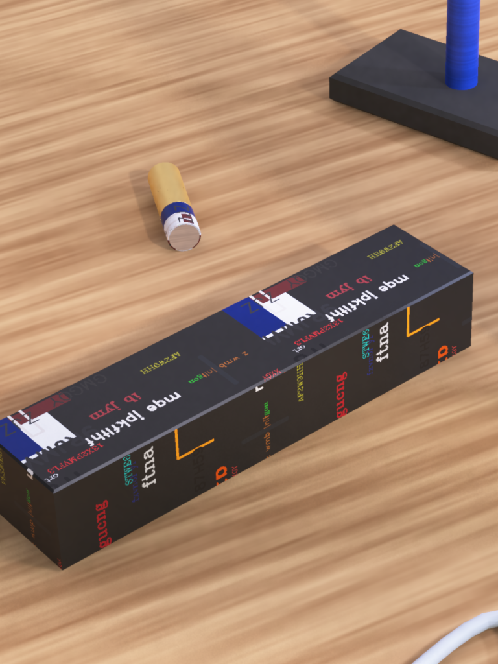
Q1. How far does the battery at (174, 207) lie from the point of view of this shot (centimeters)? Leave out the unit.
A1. 87.3

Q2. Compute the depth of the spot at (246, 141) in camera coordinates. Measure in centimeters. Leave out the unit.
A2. 94.1

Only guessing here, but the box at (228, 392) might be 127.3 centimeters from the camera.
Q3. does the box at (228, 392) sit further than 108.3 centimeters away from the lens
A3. No

